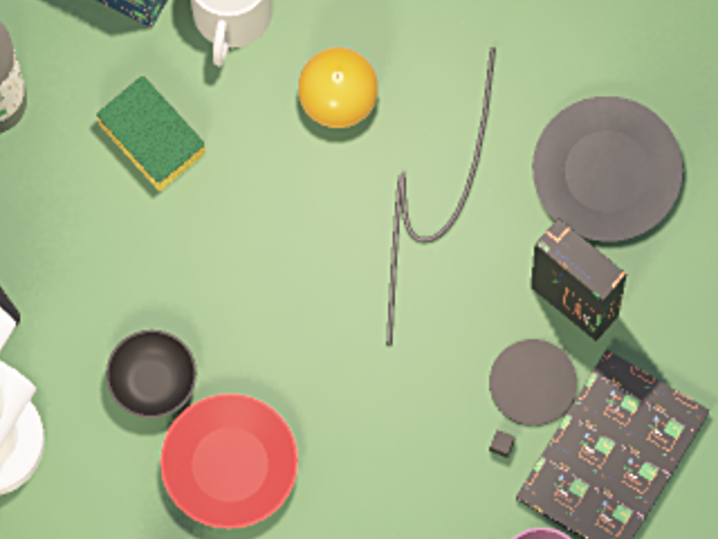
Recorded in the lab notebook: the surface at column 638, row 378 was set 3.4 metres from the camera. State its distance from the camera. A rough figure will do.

3.4 metres

